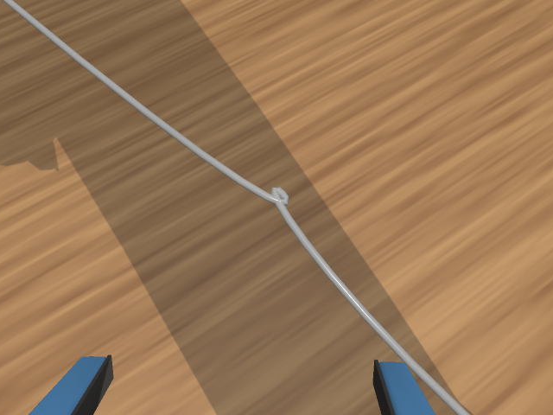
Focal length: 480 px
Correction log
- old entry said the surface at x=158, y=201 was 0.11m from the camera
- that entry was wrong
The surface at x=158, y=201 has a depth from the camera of 0.2m.
